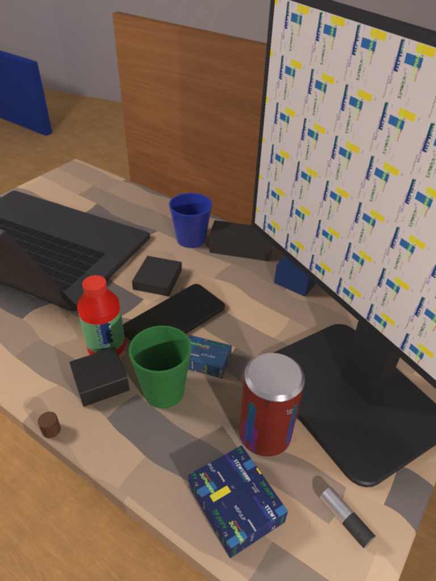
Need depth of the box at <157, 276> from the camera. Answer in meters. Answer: 0.794
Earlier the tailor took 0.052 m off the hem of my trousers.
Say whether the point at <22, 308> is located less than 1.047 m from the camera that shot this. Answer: yes
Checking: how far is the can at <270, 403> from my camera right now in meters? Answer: 0.502
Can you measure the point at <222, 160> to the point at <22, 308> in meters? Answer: 0.586
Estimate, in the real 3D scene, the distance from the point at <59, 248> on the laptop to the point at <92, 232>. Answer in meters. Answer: 0.072
